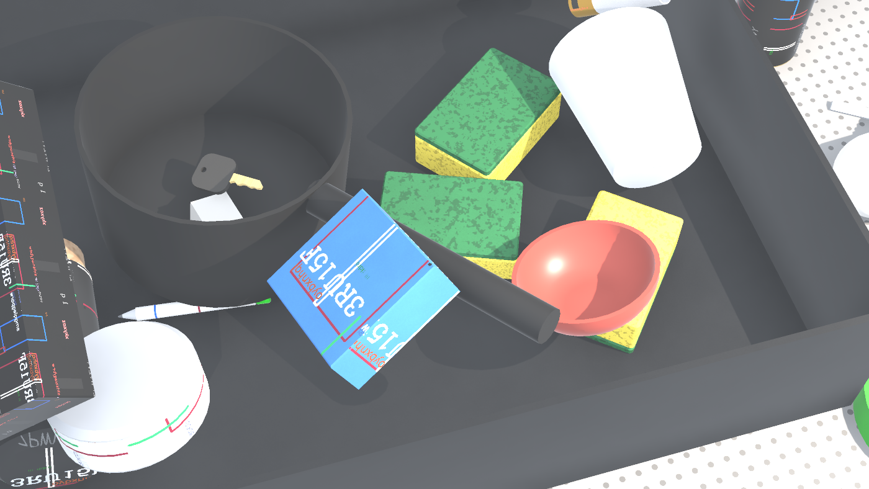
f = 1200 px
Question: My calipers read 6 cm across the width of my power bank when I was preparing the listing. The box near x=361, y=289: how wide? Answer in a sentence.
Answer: The physical width of the box near x=361, y=289 comes out to 8 cm.

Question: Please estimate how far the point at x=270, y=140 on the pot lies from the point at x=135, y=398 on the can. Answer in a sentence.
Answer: Measured point to point, the point at x=270, y=140 on the pot and the point at x=135, y=398 on the can are 27 cm apart.

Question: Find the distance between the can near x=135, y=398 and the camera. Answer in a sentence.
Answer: The can near x=135, y=398 sits 63 cm from the camera.

